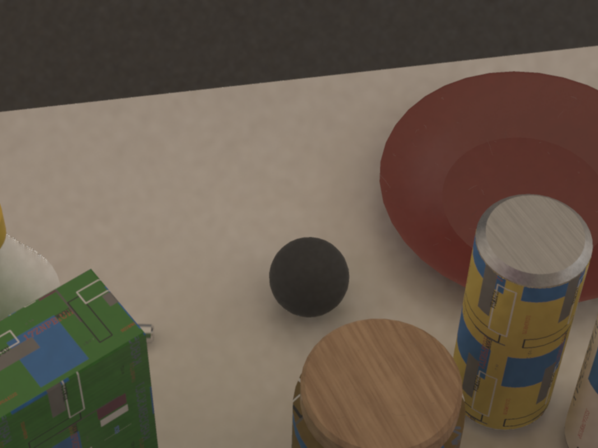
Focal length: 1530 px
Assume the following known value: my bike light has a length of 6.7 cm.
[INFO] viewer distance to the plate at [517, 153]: 89.1 cm
